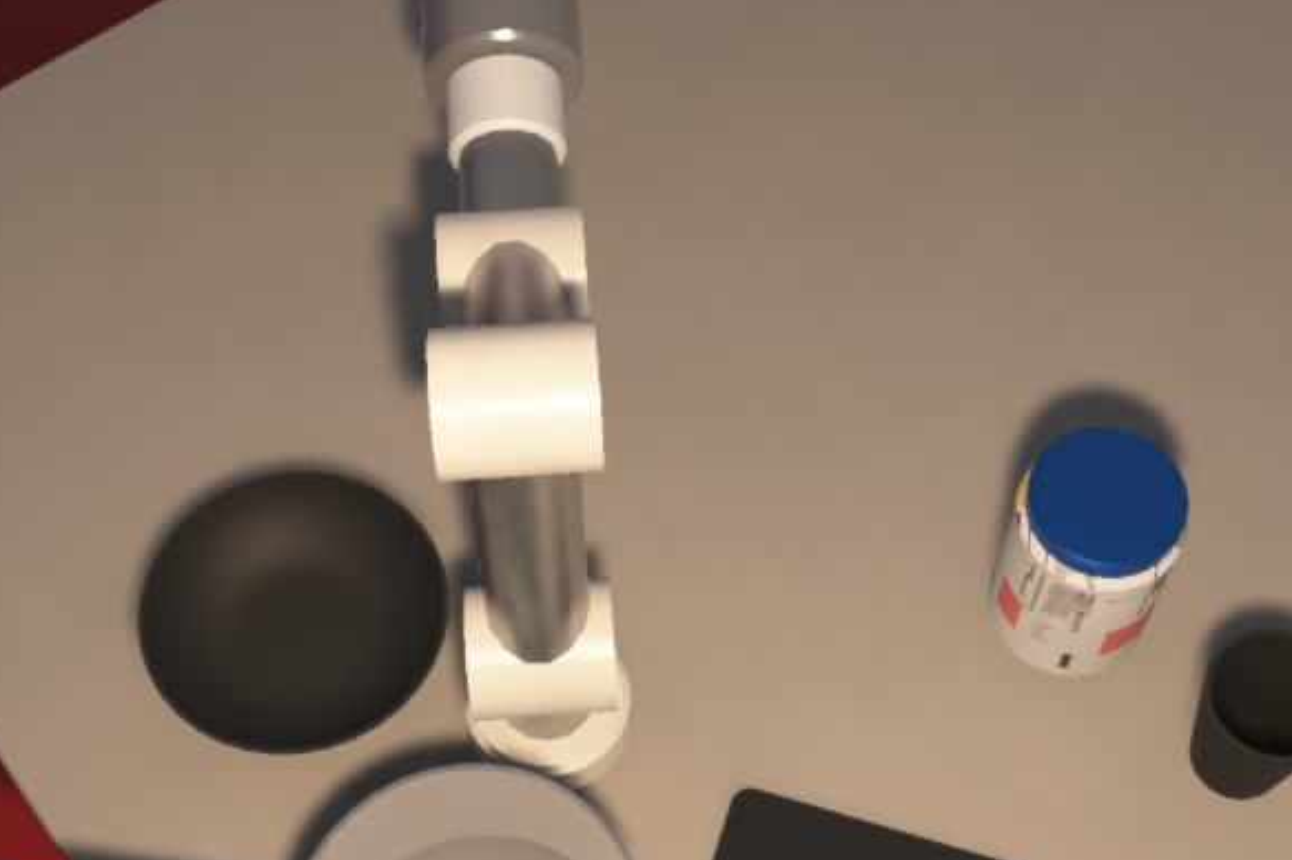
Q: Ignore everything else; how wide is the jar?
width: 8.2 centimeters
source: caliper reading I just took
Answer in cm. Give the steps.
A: Actual span ≈ 8.2 cm (given)
So the width is 8.2 cm.
